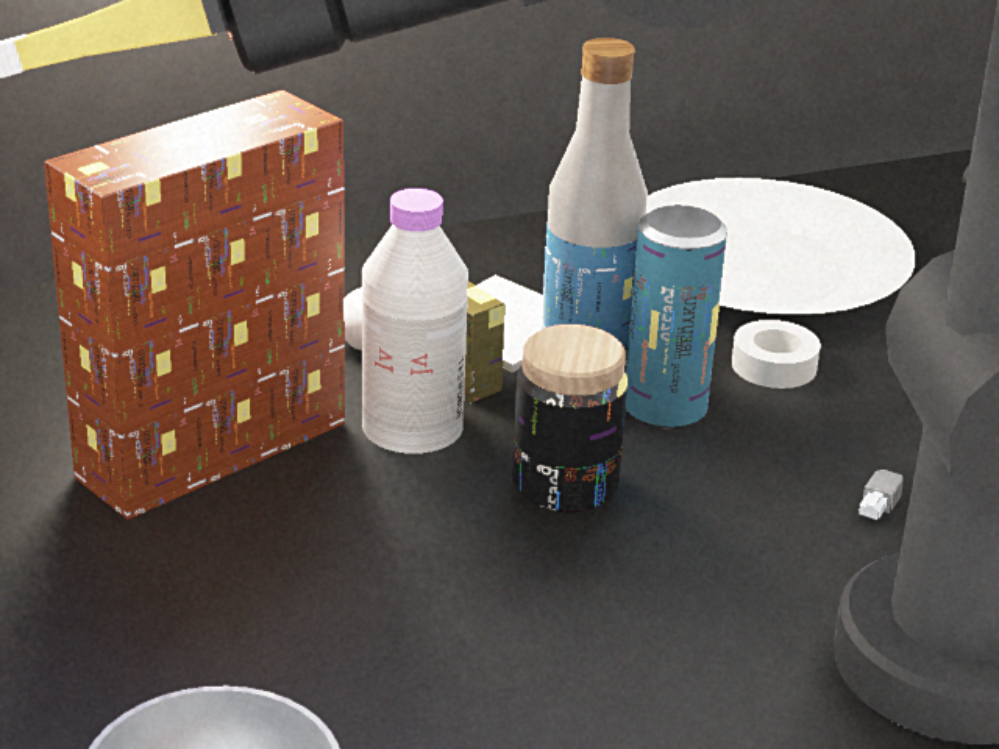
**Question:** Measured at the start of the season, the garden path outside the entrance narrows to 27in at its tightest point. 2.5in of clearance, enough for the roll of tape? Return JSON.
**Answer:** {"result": true}

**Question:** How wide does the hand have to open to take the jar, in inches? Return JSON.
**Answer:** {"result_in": 2.4}

